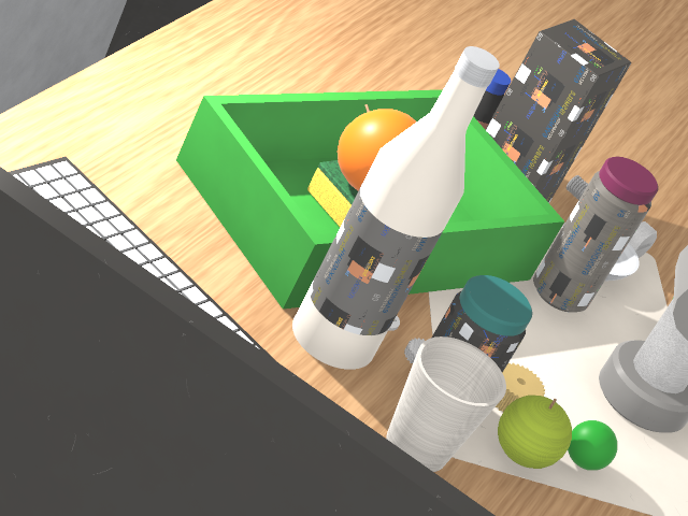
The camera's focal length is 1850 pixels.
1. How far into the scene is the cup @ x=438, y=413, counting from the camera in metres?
1.46 metres
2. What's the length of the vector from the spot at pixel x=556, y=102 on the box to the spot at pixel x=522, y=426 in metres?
0.38 metres
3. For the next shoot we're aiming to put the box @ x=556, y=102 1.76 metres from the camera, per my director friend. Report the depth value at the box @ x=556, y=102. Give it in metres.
1.77 metres
